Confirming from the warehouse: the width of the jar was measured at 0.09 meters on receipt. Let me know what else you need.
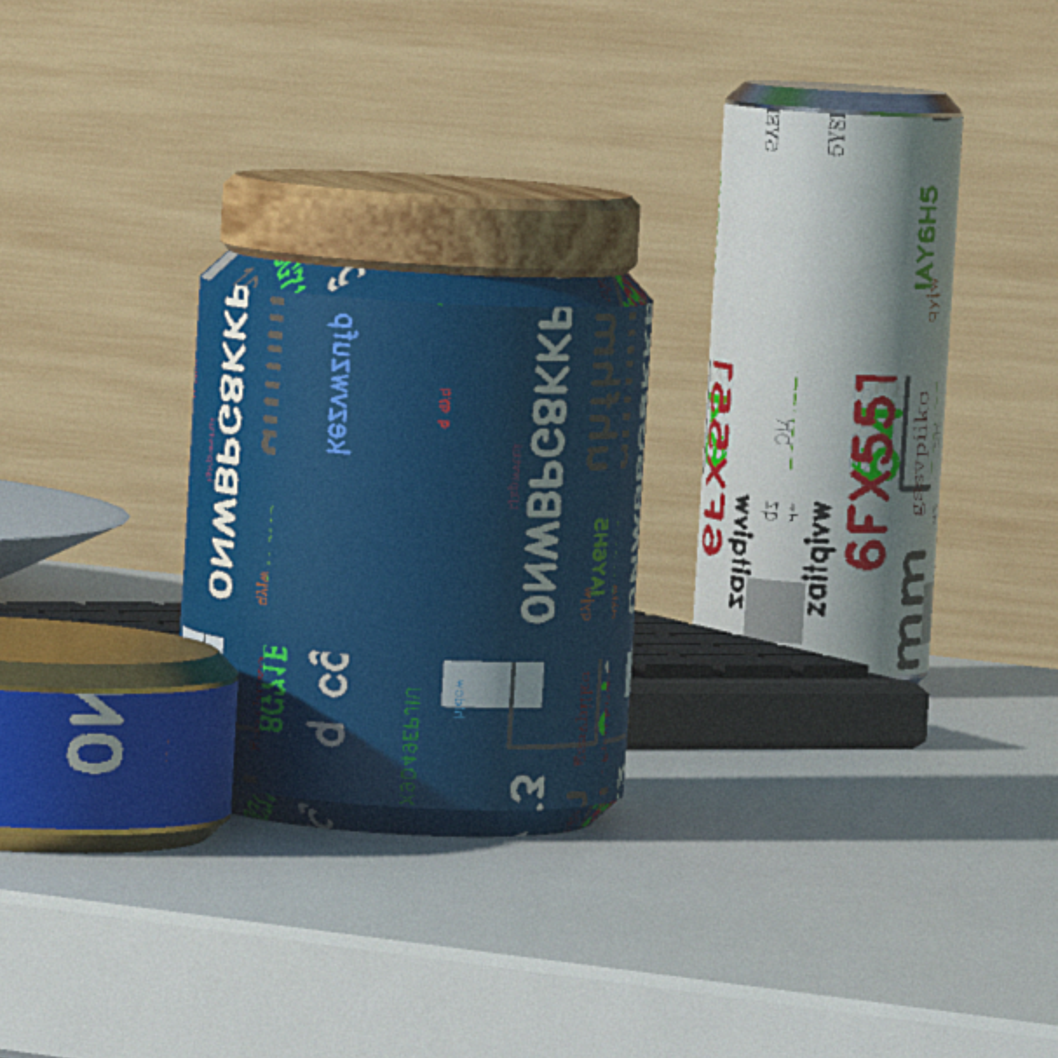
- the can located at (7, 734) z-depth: 1.67 meters
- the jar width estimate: 0.09 meters
